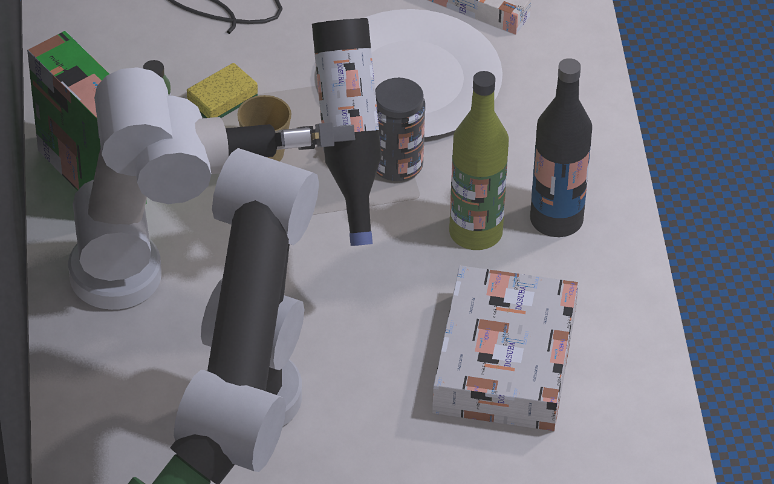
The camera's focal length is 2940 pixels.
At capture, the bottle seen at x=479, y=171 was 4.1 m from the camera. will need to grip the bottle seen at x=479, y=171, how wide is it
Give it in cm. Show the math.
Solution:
Distance = 410.0 cm (given)
Endpoints: (452, 159), (507, 161)
Size in the image = √((507 − 452)² + (161 − 159)²) = 55 px
True size = distance × size in the image / focal length = 410.0 × 55 / 2940 = 7.7 cm
